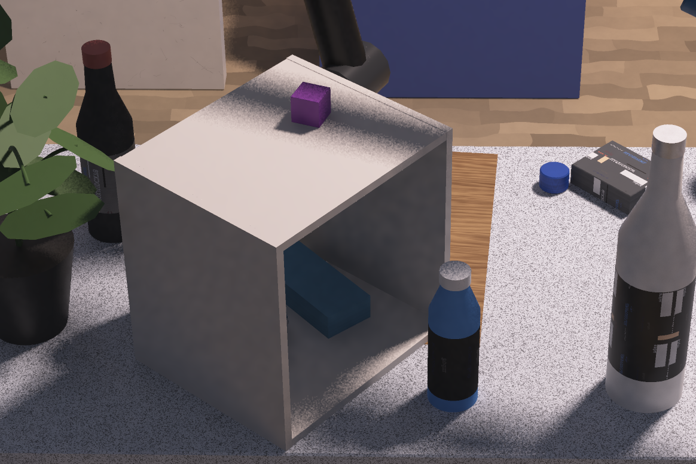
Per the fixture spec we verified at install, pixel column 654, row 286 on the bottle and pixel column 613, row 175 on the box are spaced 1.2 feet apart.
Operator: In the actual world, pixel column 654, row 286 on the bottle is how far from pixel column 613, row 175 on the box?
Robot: 1.2 feet
